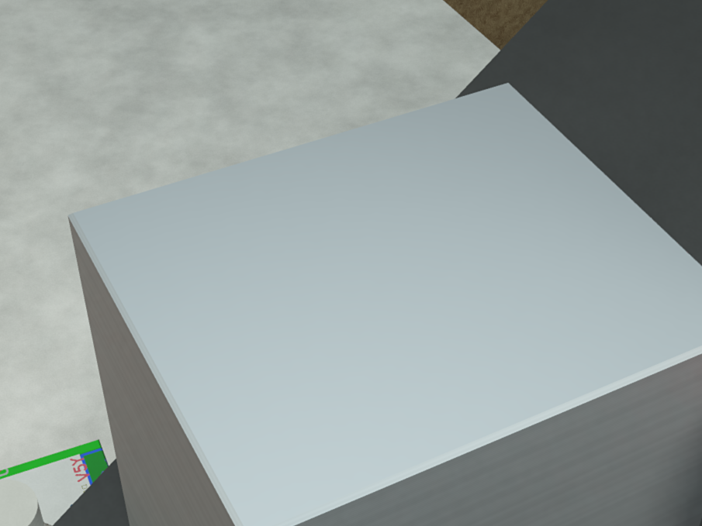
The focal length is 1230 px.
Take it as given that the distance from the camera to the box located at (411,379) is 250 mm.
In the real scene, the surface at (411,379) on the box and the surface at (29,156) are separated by 1439 mm, point to point.
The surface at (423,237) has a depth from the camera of 282 mm.
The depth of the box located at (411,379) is 250 mm.
